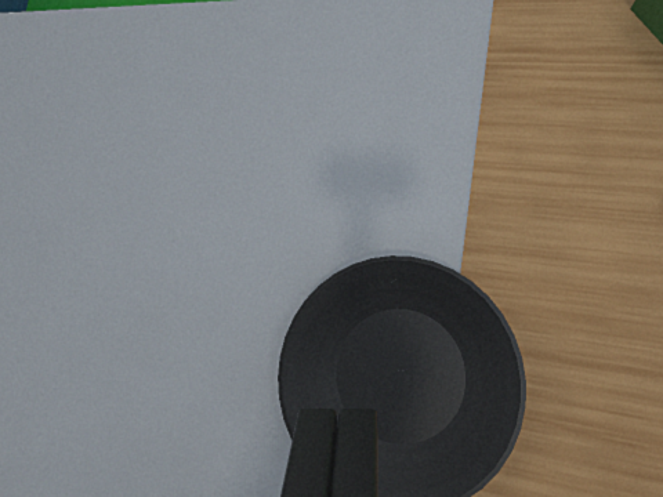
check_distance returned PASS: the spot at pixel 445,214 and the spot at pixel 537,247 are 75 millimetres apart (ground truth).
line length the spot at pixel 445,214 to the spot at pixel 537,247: 75 millimetres.
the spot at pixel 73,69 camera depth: 472 millimetres.
